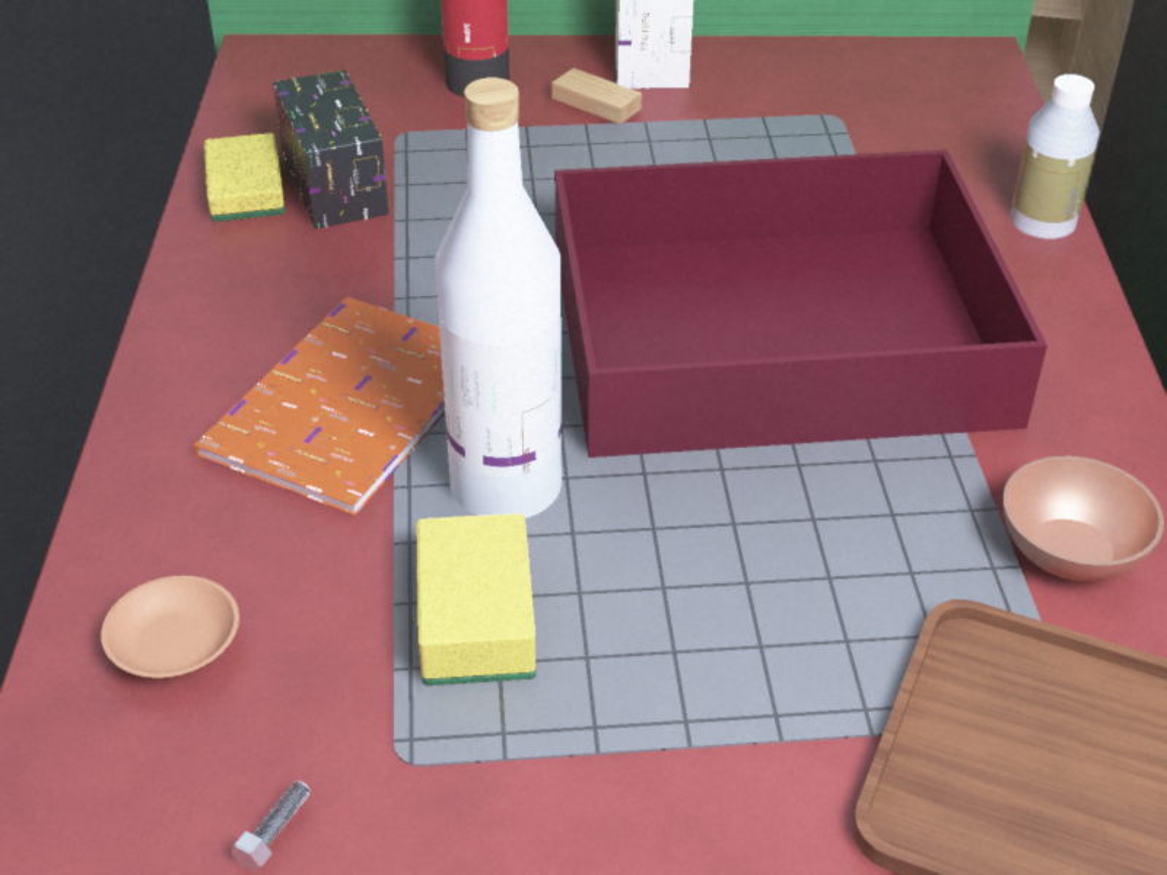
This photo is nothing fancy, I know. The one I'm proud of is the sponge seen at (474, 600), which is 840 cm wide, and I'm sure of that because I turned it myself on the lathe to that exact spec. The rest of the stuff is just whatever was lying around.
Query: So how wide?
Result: Roughly 6.7 cm. The 840 cm figure must have the wrong number or unit.
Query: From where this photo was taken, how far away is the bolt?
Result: 88.4 cm from the camera.
